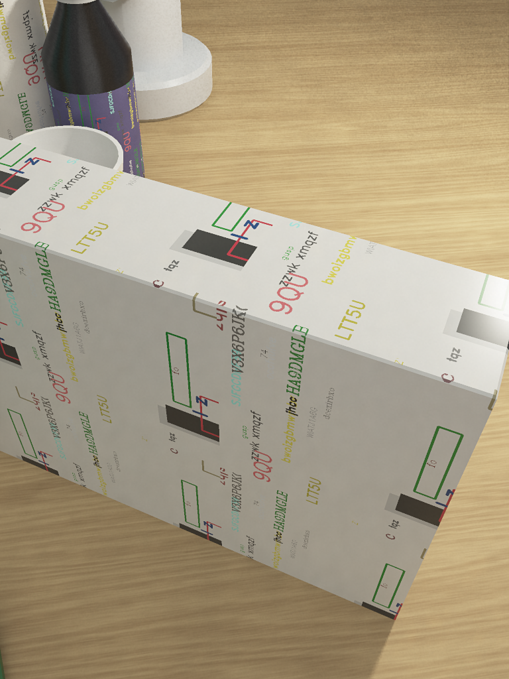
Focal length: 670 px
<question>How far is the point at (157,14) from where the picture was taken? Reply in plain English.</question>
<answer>Depth: 22.2in.</answer>
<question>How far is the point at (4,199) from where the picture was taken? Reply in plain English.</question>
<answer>Somewhere near 9.6in.</answer>
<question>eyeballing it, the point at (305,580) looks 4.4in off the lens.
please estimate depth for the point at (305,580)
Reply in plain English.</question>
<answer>Looks like 12.3in.</answer>
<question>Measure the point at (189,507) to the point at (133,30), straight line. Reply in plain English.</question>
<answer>I get 16.9in.</answer>
